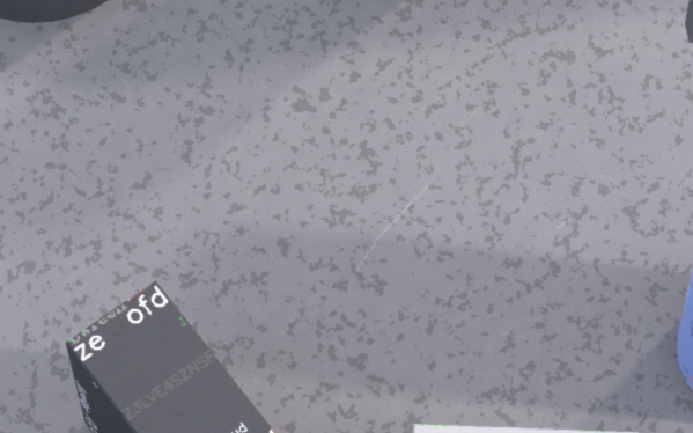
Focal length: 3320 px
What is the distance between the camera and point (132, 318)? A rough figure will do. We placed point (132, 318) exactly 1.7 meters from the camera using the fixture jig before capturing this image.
The camera is 1.7 meters from point (132, 318).

